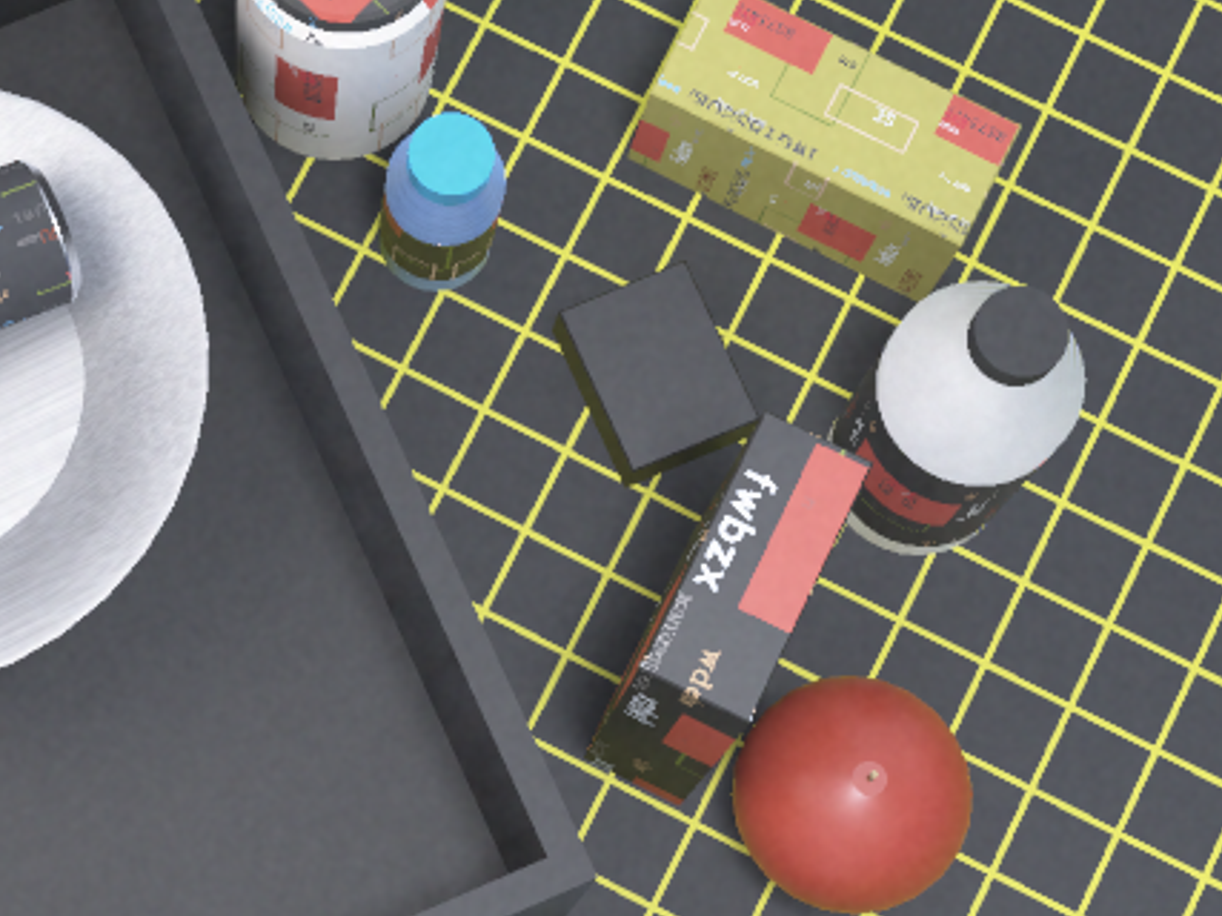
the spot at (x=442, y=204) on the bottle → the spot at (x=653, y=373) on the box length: 0.11 m
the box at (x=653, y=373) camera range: 1.39 m
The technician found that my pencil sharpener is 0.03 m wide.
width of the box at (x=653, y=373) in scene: 0.05 m
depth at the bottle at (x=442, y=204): 1.34 m
